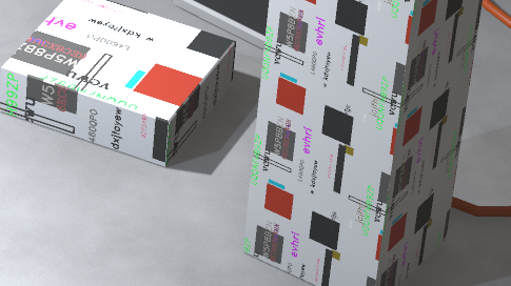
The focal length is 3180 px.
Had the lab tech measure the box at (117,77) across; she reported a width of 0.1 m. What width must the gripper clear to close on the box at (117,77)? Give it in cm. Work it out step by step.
Real size = 10.0 cm (your figure)
There's nothing to calculate: the width is 10.0 cm.
